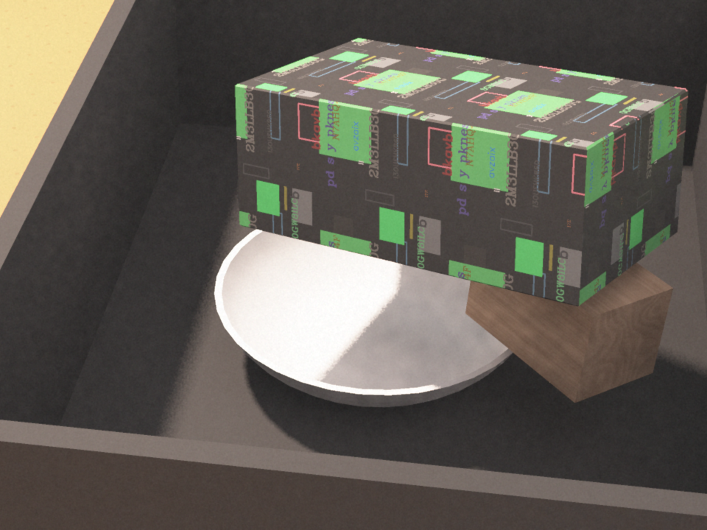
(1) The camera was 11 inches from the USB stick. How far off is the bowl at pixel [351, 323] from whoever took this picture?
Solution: 29.4 inches.
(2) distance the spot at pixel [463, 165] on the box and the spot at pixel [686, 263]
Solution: 8.9 inches.
